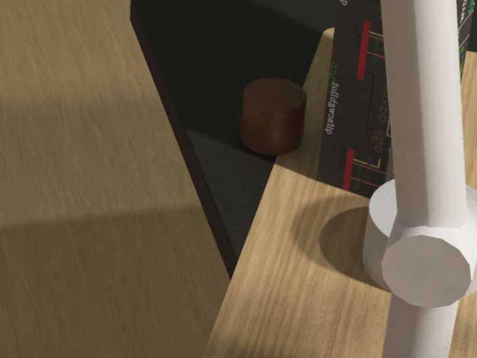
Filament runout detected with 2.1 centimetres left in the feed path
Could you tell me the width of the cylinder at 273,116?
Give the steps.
Distance from the camera ~ 132.0 cm
Edges: (242, 114), (304, 119)
Size in pixels = sqrt((304 - 242)**2 + (119 - 114)**2) = 62 px
Focal length ~ 1580 px
True size = distance from the camera * size in pixels / focal length = 132.0 * 62 / 1580 = 5.2 cm
